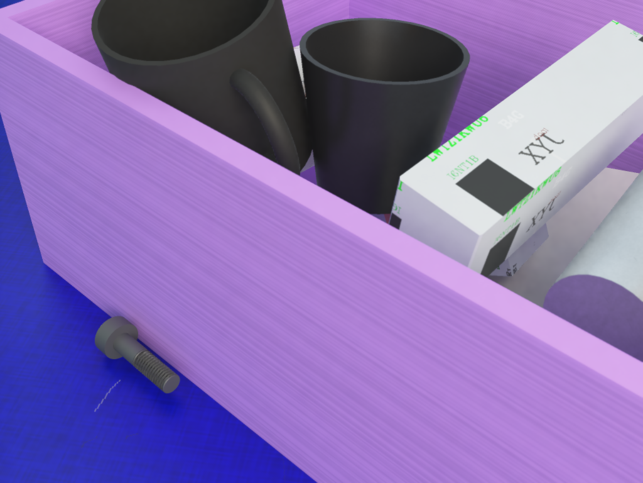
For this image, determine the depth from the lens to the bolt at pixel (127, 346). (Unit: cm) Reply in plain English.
About 45.6 centimetres from the camera.
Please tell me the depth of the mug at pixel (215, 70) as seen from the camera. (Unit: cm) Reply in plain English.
Close to 36 centimetres.
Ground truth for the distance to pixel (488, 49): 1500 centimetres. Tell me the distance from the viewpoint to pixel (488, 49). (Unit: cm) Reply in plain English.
That 1500 centimetres doesn't fit this picture. I'd estimate 56.6 centimetres.
